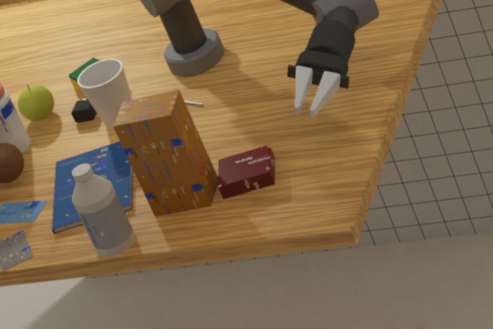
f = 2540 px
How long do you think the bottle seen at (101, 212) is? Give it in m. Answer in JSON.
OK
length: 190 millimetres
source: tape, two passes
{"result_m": 0.19}
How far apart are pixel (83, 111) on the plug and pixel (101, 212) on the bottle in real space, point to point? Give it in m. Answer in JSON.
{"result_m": 0.52}
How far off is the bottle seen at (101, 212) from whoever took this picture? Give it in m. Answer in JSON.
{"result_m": 4.77}
